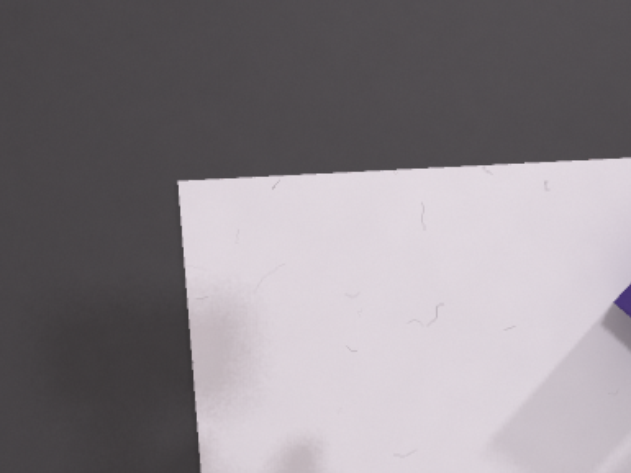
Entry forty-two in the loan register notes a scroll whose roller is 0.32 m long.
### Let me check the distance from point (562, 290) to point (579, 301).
0.007 m.

